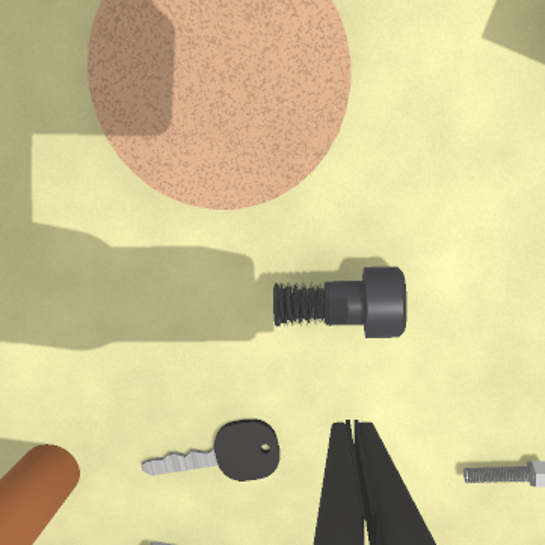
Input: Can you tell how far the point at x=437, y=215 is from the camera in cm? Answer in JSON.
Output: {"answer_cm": 19.1}
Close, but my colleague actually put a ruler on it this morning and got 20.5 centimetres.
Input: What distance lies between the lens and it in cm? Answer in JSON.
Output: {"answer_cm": 20.5}
